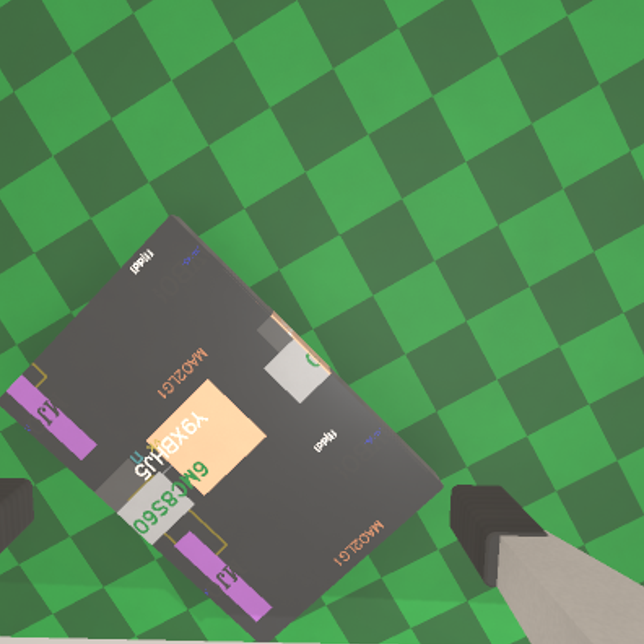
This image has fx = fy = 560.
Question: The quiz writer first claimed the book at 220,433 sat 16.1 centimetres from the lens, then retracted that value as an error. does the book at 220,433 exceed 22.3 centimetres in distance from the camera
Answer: Yes.

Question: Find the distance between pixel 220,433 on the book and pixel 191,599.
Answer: 12.7 centimetres.

